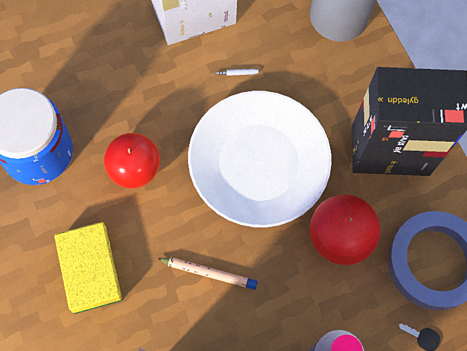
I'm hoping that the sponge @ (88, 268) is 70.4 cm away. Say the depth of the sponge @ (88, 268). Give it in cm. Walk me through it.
Actual size ~ 5.8 cm
Edges: (62, 273), (113, 262)
Apparent size = sqrt((113 - 62)**2 + (273 - 262)**2) = 52 px
Focal length ~ 830 px
Depth = focal length * actual size / apparent size = 830 * 5.8 / 52 = 92.6 cm
